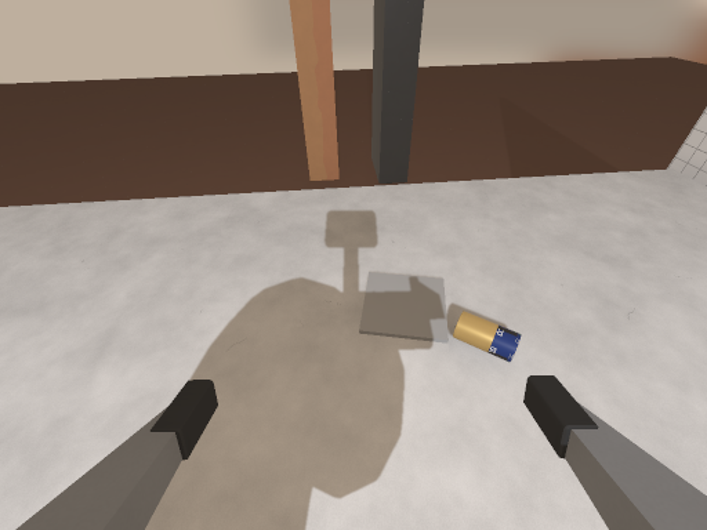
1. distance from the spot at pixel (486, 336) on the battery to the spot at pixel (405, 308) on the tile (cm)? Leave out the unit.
8
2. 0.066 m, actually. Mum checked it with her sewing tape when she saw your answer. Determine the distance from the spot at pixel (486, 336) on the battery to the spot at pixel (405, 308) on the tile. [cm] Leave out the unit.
6.6
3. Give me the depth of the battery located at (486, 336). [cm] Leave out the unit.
22.8
